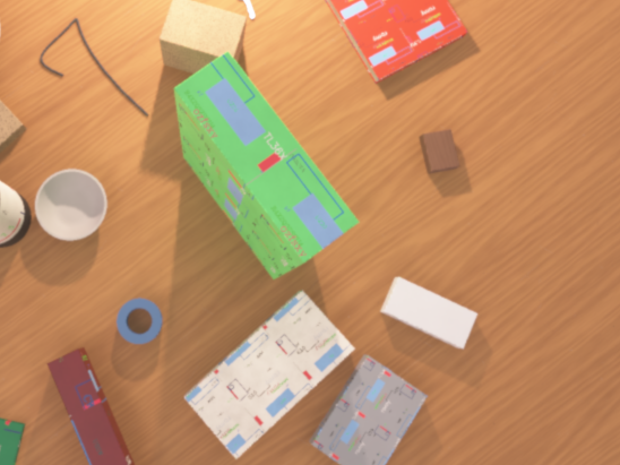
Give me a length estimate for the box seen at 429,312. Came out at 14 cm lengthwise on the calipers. 14 cm.
